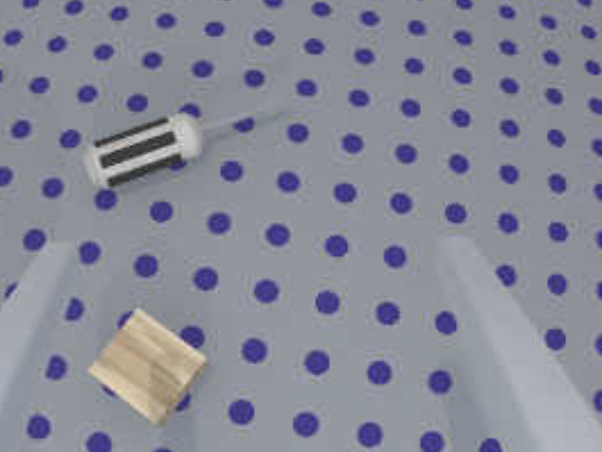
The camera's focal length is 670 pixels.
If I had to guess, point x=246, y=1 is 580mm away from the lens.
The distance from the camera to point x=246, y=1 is 274mm.
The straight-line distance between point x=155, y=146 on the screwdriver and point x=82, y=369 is 80mm.
